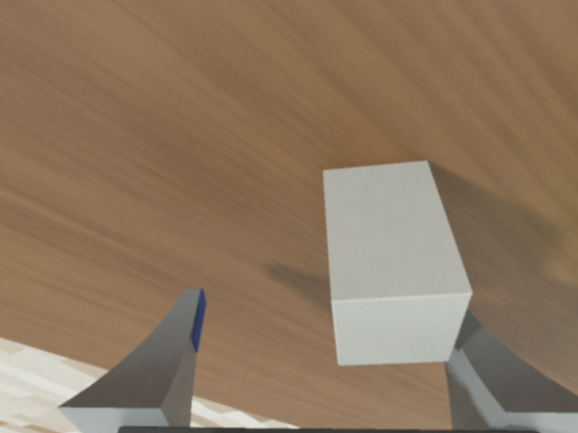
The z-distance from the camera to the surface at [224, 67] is 97 mm.
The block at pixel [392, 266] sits 92 mm from the camera.
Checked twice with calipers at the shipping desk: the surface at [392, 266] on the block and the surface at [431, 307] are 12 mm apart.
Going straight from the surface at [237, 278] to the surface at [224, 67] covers 87 mm.
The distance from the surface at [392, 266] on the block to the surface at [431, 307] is 12 mm.
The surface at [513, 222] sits 135 mm from the camera.
